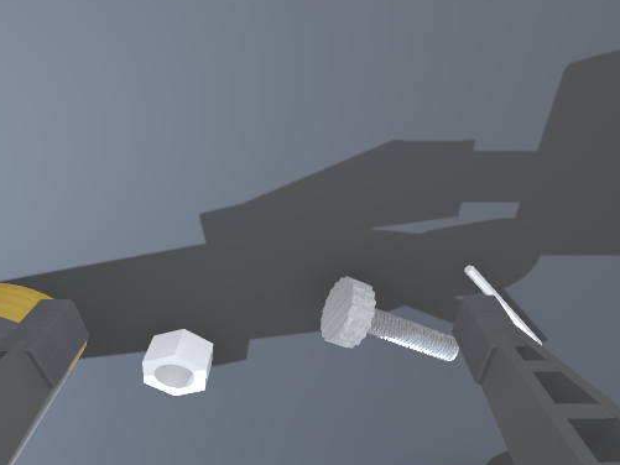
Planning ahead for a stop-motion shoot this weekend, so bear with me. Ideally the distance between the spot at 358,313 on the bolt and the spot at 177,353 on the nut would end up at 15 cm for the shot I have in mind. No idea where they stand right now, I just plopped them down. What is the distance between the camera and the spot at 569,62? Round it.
9 cm.
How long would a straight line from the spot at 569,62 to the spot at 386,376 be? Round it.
About 14 cm apart.
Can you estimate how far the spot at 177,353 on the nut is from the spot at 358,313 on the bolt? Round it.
Straight line: 8 cm.
